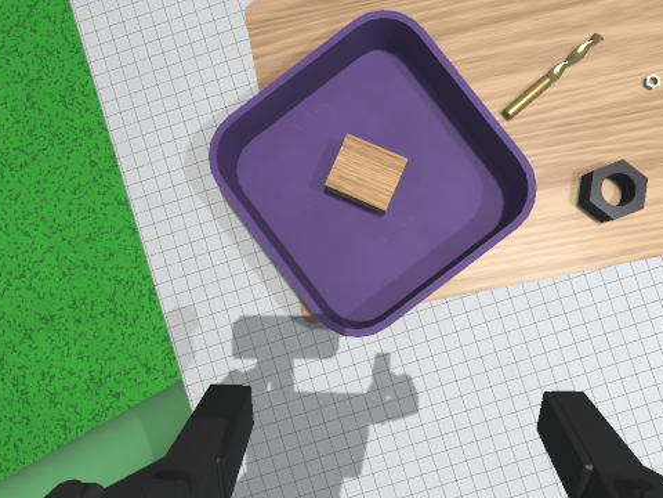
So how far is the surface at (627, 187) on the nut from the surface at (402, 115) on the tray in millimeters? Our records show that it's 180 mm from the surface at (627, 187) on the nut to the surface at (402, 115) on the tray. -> 180 mm
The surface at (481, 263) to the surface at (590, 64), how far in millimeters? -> ~180 mm
